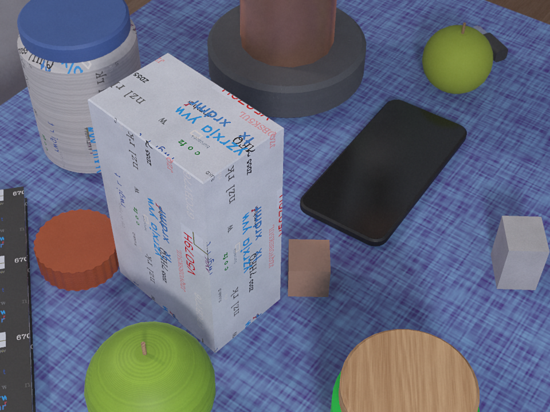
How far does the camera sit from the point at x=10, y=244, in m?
0.64 m.
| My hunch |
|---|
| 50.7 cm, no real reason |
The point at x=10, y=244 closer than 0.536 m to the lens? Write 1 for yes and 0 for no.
0
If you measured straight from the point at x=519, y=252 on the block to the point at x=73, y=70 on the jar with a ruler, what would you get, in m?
Around 0.337 m.
